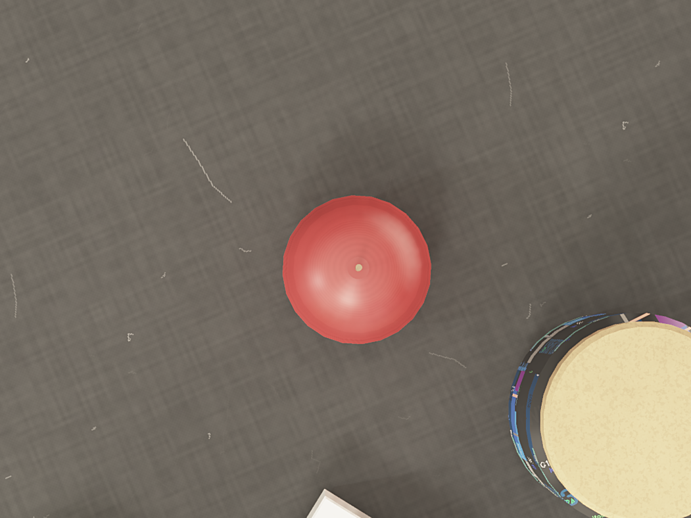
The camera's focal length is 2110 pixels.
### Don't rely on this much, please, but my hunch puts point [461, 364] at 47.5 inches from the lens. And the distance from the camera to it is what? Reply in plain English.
About 34.8 inches from the camera.

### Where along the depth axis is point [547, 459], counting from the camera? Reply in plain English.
Close to 31.1 inches.

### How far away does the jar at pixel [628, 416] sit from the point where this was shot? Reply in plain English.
That's 30.5 inches.

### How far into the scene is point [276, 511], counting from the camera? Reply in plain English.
Roughly 34.6 inches.

